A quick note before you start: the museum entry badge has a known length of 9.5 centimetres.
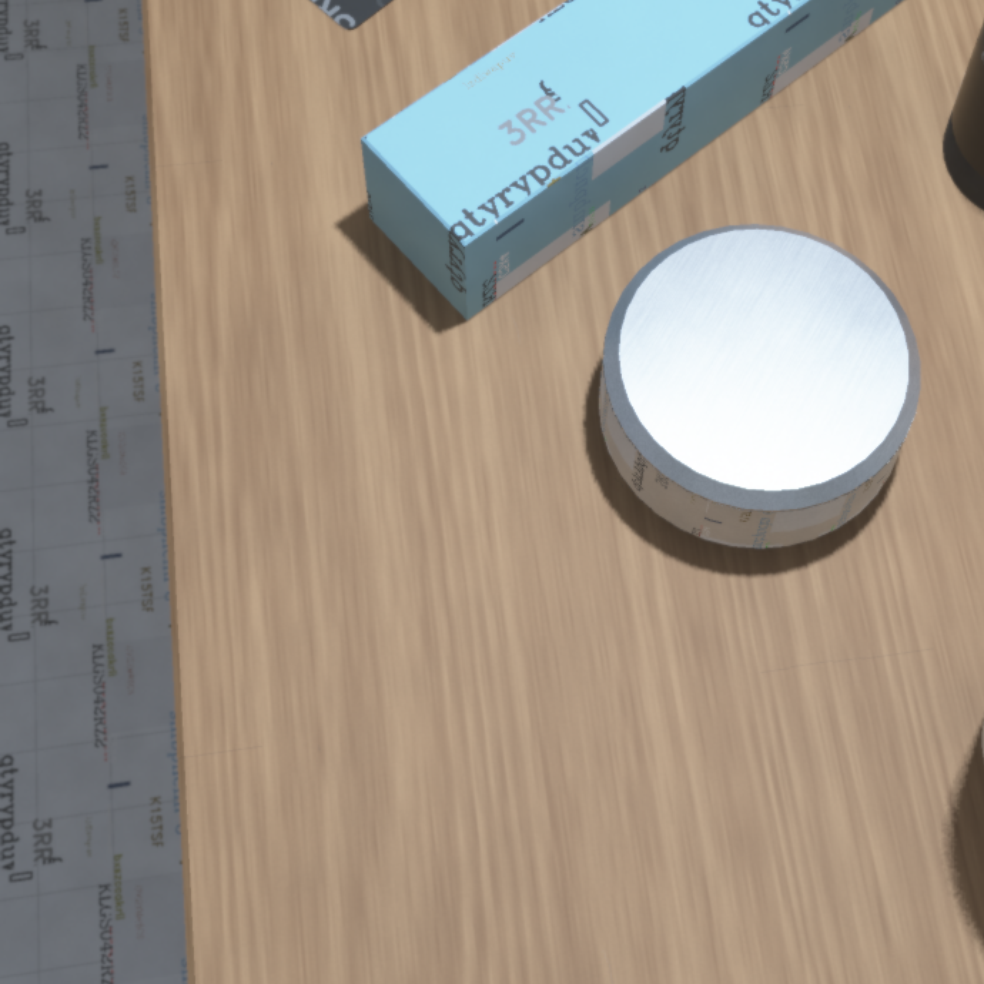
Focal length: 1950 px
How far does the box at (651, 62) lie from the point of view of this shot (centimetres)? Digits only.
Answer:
54.7
